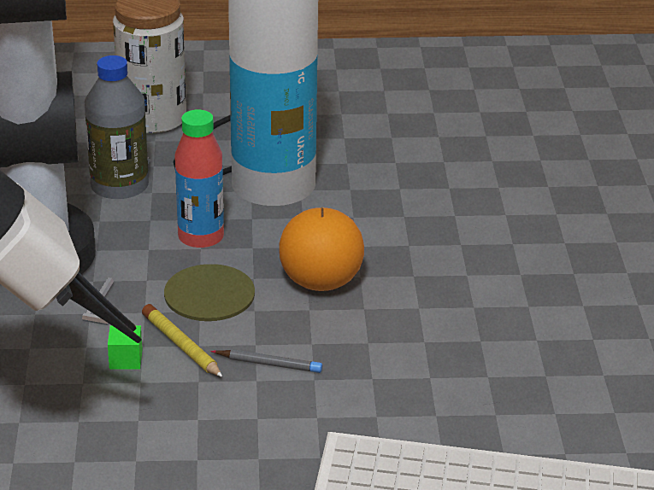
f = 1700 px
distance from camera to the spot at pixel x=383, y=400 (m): 1.5
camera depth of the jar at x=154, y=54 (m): 1.8
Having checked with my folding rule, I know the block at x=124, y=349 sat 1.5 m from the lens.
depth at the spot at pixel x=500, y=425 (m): 1.46
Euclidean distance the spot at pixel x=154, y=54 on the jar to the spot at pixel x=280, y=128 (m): 0.19
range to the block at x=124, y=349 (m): 1.5
